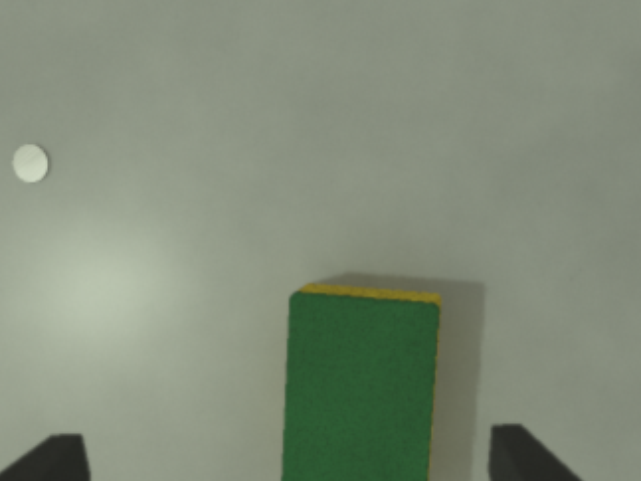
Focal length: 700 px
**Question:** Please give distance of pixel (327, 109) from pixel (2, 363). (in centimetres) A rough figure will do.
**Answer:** 24 cm

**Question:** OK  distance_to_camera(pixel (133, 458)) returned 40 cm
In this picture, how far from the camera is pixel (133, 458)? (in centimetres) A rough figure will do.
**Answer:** 40 cm

